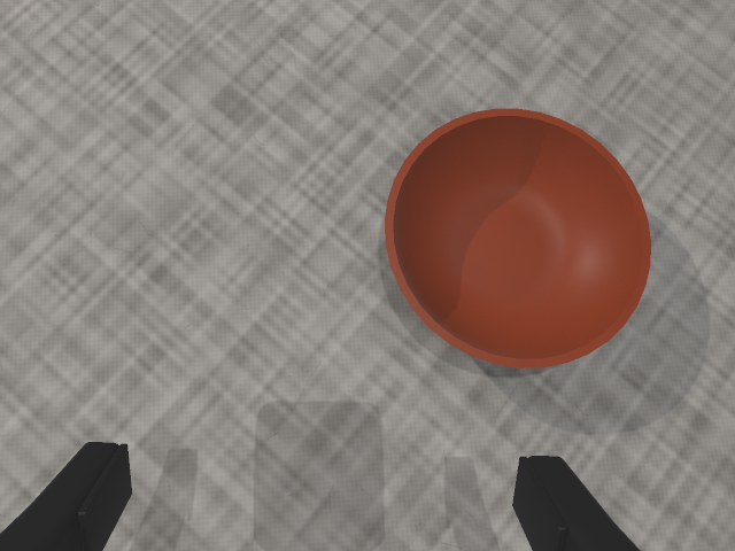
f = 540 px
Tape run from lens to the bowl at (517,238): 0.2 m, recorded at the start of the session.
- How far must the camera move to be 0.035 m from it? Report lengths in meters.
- 0.165 m
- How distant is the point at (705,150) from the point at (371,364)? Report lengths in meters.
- approx. 0.154 m
